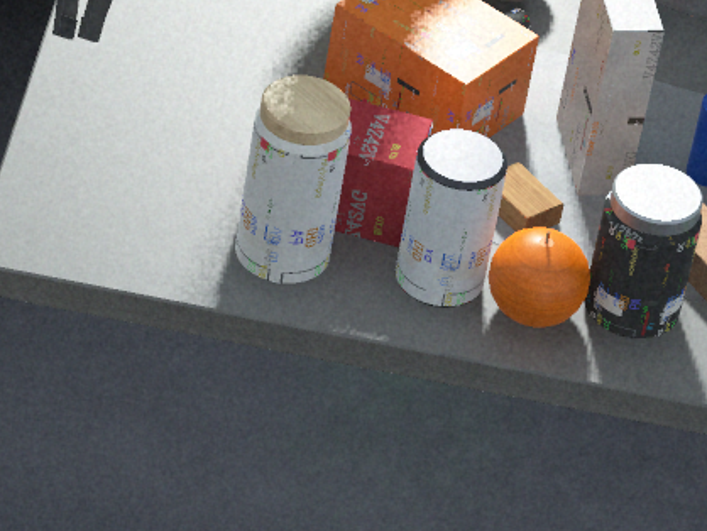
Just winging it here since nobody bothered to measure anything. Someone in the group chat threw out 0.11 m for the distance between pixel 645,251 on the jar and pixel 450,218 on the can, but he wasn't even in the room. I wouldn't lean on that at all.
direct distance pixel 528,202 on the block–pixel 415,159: 0.11 m
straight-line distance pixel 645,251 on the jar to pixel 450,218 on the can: 0.14 m
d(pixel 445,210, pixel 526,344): 0.12 m
